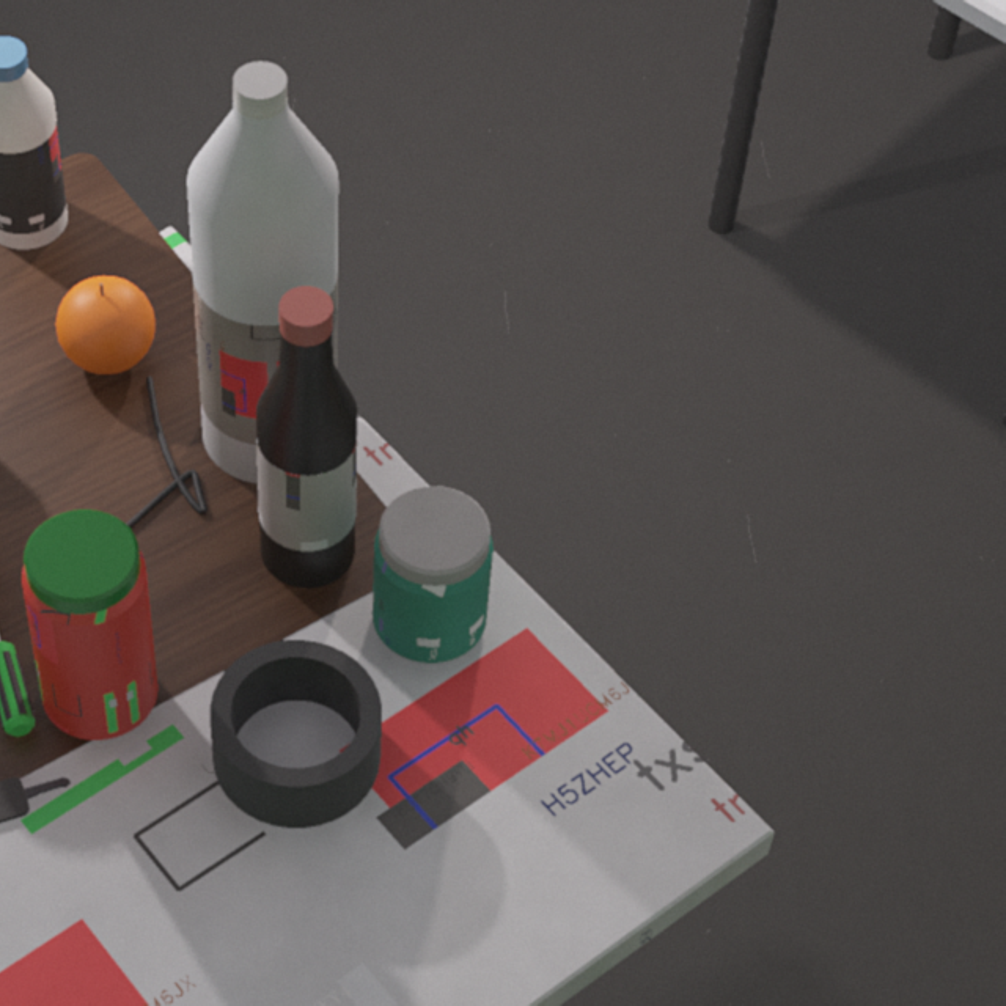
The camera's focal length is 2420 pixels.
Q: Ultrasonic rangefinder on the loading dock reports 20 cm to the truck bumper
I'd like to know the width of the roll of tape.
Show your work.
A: Depth ≈ 139.4 cm
Edges: (211, 734), (381, 734)
Span in the image = 381 - 211 = 170 px
Actual span = depth * span in the image / focal length = 139.4 * 170 / 2420 = 9.8 cm
